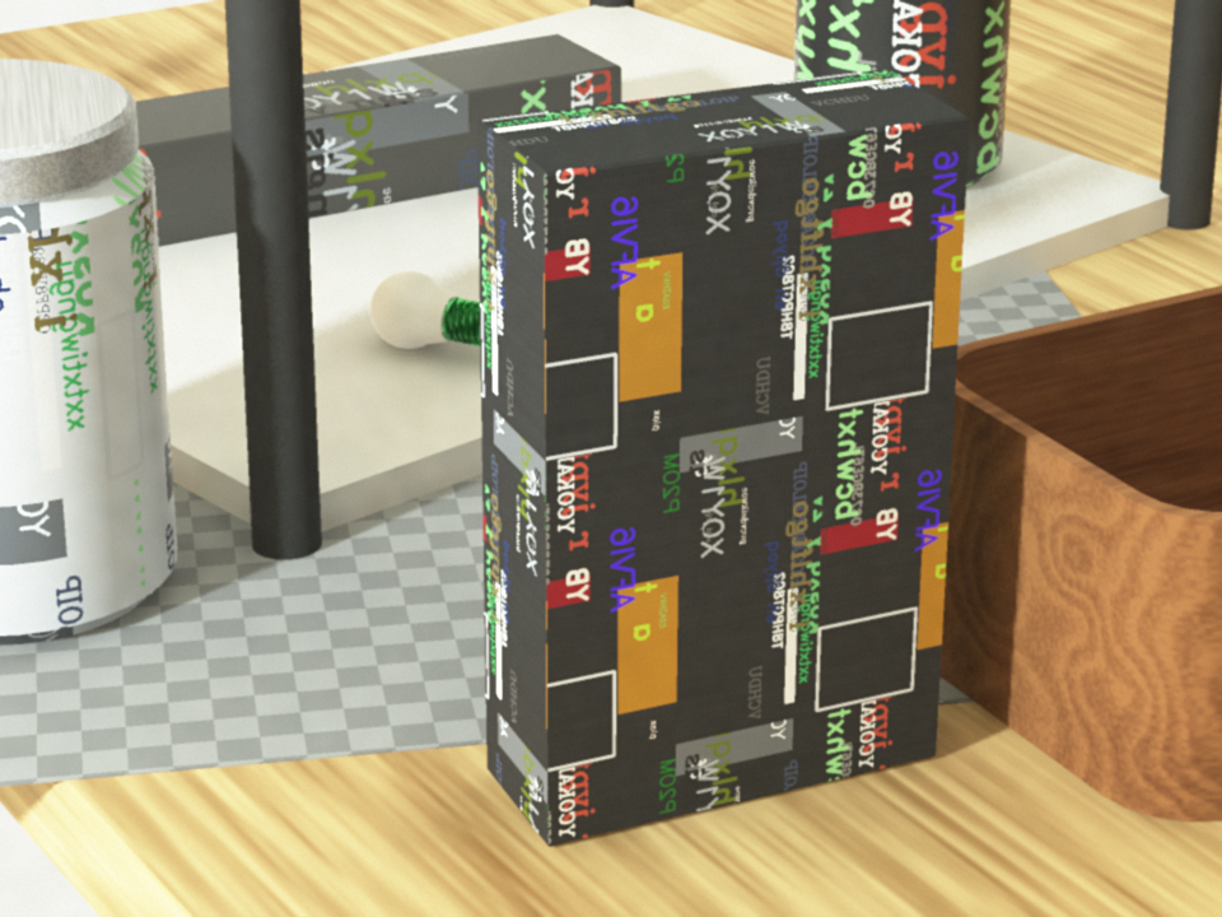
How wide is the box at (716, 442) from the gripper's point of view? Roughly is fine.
11cm.
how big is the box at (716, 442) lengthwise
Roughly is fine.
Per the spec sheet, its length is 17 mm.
It looks closer to 17cm, so I'd double-check that 17 mm.
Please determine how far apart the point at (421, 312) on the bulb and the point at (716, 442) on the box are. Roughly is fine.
27cm.
